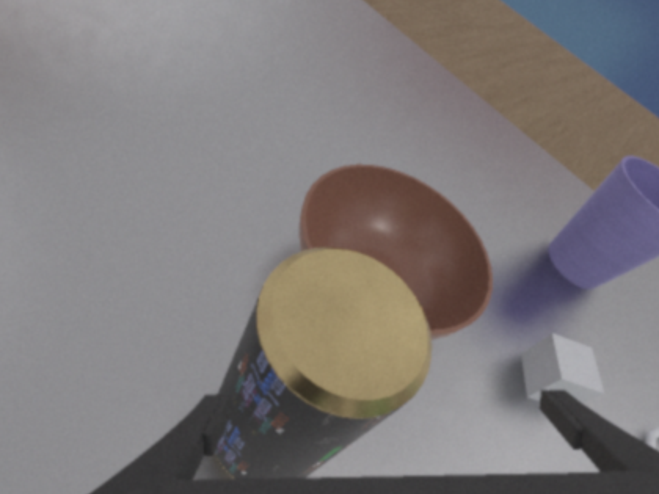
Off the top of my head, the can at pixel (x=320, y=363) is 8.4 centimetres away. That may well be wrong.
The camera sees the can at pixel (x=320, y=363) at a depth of 13.5 centimetres.
